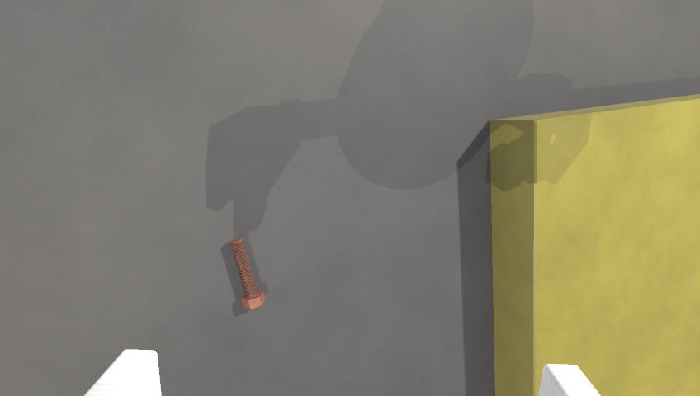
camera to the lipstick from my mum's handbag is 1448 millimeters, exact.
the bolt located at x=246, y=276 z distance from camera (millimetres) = 201
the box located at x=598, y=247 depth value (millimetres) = 249
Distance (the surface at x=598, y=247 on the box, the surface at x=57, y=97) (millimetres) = 281
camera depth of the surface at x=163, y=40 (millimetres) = 178
